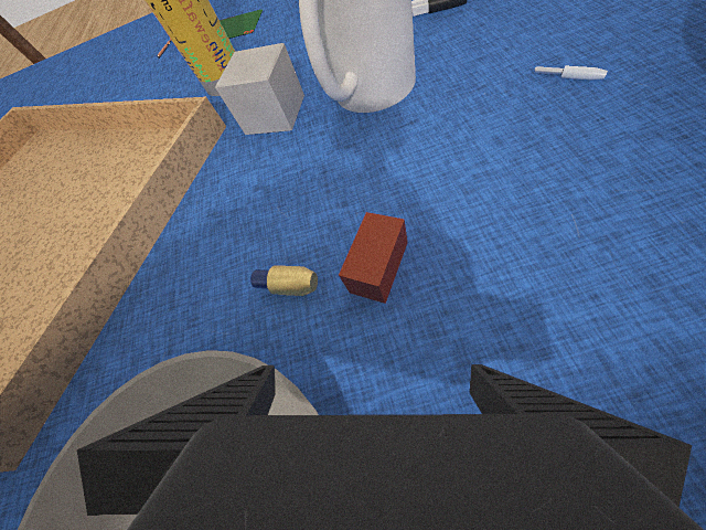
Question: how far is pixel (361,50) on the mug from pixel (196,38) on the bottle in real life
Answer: 0.164 metres

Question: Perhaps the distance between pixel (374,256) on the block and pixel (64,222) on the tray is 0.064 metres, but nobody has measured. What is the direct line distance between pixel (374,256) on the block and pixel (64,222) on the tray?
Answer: 0.286 metres

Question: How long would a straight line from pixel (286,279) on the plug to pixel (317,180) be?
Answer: 0.089 metres

